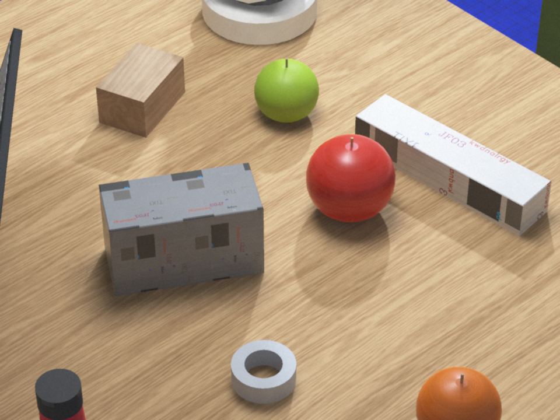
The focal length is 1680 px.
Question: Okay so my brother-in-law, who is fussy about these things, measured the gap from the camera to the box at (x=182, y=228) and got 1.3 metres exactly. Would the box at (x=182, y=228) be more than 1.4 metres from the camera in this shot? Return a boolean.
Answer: False

